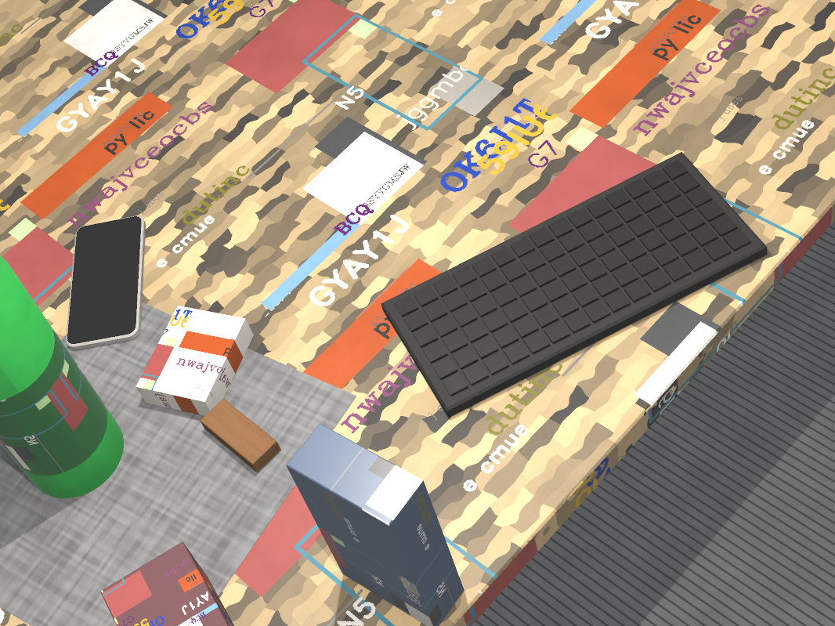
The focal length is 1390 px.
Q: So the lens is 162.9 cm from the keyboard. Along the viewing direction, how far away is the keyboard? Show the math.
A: Distance from the camera = 162.9 cm (given)
Answer: 162.9 cm
